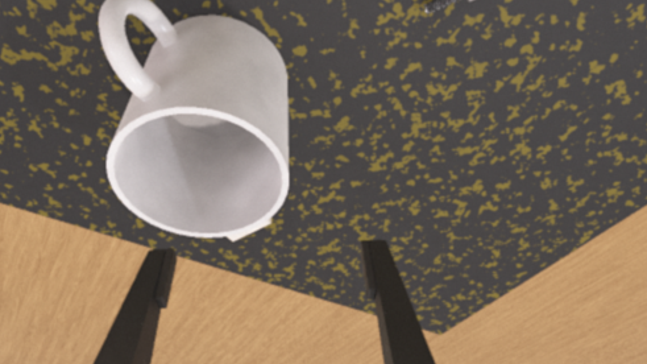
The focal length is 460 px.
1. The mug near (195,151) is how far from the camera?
28.5 centimeters
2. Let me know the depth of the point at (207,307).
209.3 centimeters
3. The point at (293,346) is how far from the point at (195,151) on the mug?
229.1 centimeters
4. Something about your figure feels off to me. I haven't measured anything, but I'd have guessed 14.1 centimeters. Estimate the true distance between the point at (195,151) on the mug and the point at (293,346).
229.1 centimeters
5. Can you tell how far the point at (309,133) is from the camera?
31.1 centimeters
